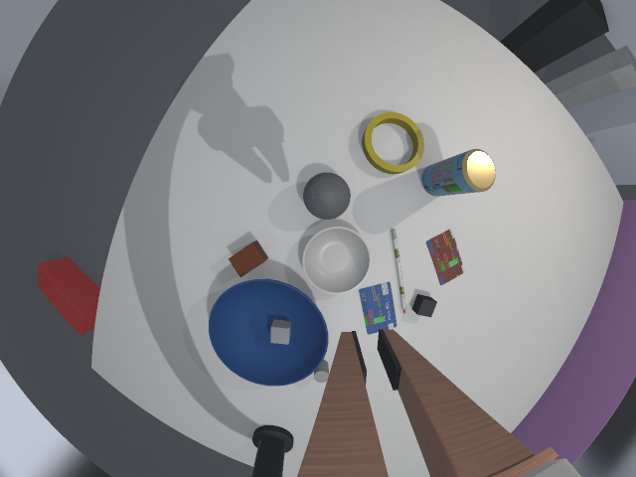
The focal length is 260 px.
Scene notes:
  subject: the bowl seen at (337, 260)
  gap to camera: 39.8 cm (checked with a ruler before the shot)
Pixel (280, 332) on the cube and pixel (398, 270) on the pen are 21.1 cm apart.
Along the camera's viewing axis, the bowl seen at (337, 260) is 39.8 cm out.
